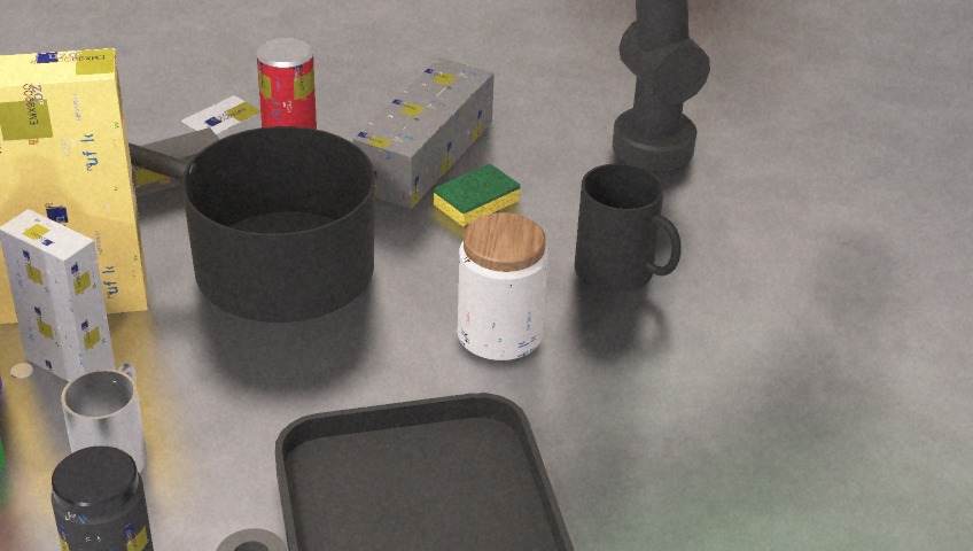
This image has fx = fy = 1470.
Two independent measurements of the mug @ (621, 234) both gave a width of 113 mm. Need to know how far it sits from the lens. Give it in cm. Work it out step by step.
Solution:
Actual size = 11.3 cm, as given
Edge pixels: (579, 224), (678, 233)
Apparent size = sqrt((678 - 579)^2 + (233 - 224)^2) = 99 px
Distance from the camera = focal length * actual size / apparent size = 1470 * 11.3 / 99 = 167.8 cm
